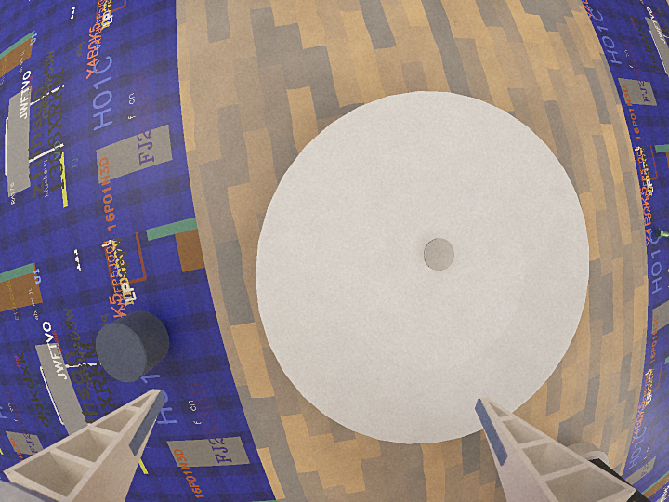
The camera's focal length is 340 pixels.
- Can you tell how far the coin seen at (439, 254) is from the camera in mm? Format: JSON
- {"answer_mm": 188}
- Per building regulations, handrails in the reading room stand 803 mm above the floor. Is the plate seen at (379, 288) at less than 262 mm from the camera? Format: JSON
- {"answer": true}
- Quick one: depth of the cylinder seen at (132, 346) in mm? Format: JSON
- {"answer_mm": 159}
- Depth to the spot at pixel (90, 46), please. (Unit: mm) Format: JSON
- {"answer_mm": 178}
